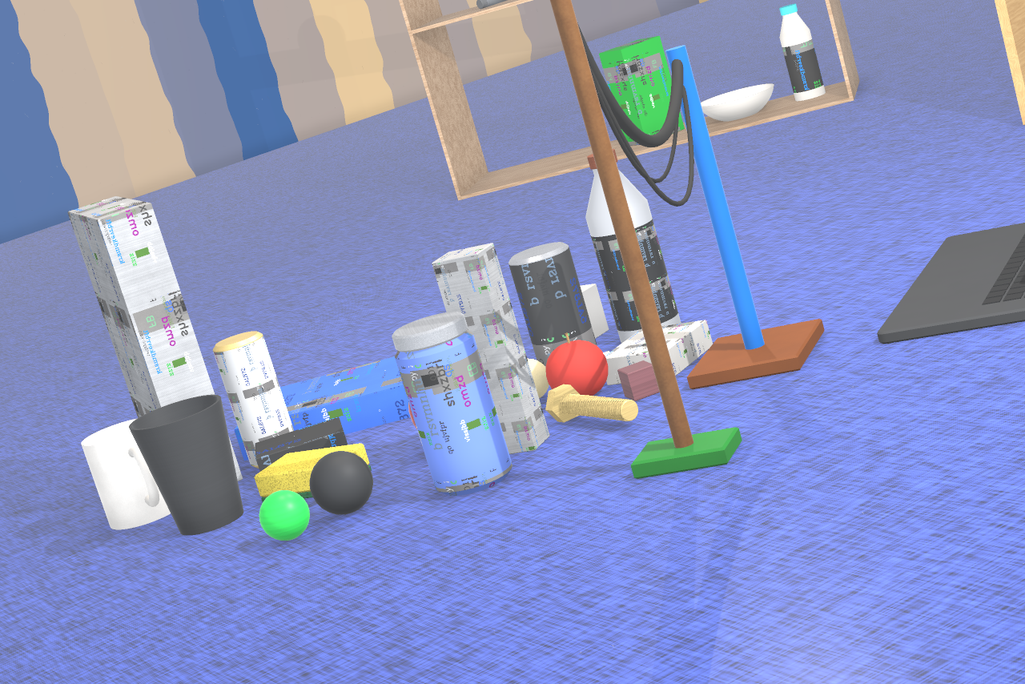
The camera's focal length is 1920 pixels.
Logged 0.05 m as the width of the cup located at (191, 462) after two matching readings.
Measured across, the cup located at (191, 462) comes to 0.05 m.
